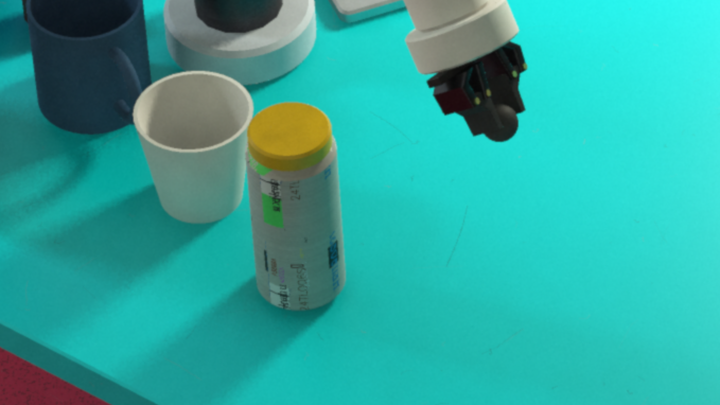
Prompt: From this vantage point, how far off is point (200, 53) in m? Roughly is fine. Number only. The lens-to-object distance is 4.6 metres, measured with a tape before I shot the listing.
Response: 4.6

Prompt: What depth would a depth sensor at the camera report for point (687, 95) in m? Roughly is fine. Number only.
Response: 4.6

